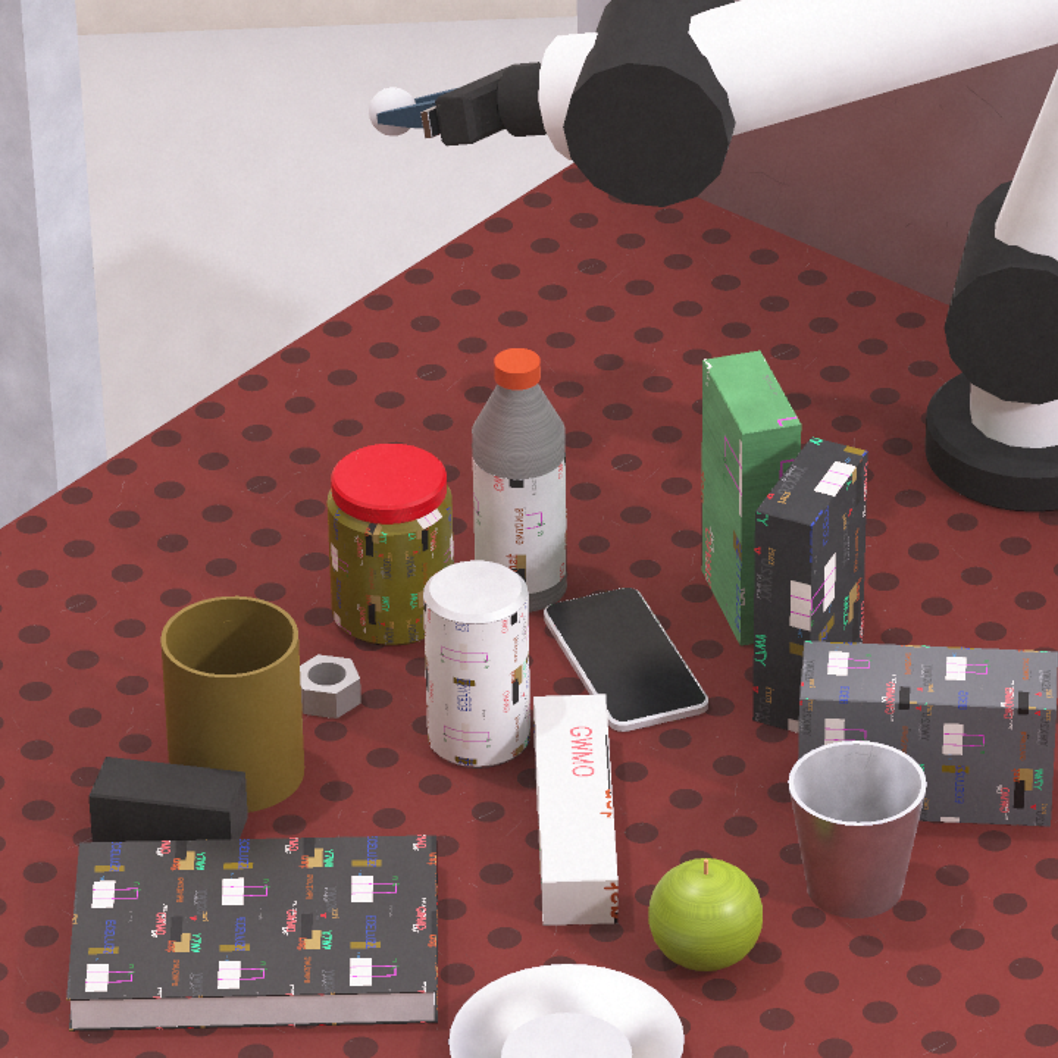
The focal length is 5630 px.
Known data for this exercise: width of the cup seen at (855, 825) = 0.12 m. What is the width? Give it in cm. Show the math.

Real span ≈ 12.0 cm (from the question)
Answer: 12.0 cm
